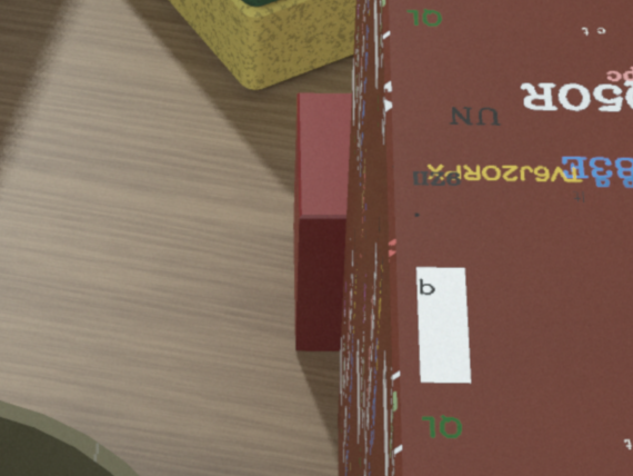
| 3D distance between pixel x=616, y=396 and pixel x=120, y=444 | 0.25 m |
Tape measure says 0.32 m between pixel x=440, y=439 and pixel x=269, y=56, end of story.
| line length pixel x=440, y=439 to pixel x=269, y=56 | 0.32 m |
